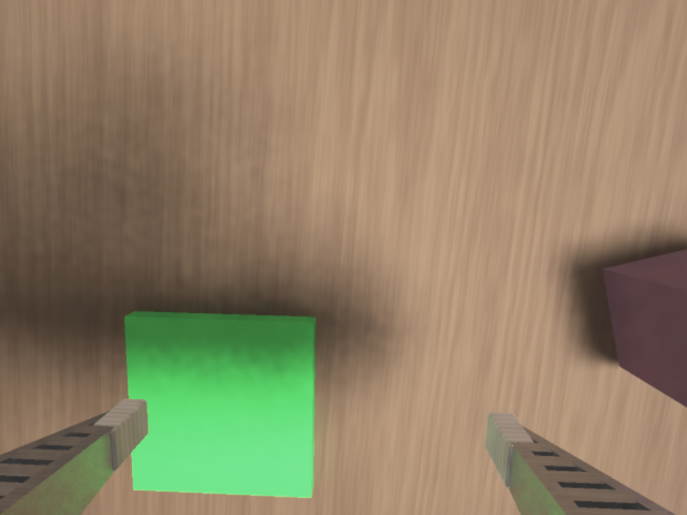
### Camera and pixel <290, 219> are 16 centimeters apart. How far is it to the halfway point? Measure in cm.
It works out to 8 centimeters.

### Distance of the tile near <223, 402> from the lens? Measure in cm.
16.3 centimeters from the camera.

